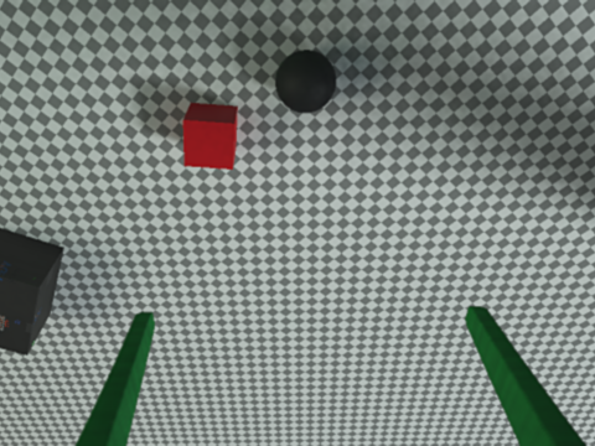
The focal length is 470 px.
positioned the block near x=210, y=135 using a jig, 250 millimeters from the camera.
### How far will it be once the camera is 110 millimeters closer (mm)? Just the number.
140

